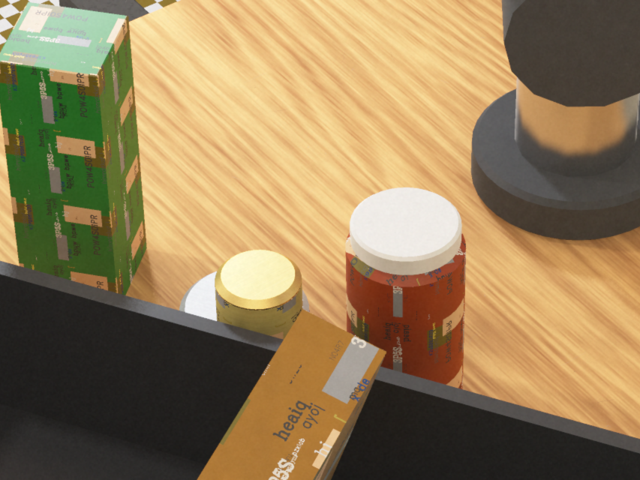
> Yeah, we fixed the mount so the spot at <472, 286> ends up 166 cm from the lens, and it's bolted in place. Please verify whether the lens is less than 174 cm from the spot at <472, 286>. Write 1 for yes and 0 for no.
1
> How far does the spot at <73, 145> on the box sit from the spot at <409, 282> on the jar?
22 cm
